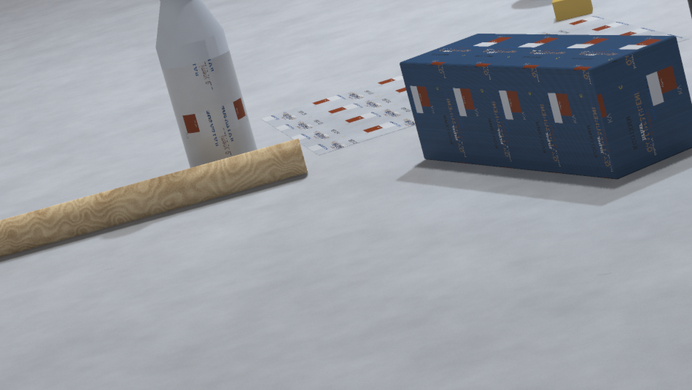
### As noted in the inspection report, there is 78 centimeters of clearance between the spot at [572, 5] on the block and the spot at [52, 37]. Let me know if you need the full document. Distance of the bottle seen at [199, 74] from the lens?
126 centimeters.

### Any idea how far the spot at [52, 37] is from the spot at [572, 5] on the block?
78 centimeters.

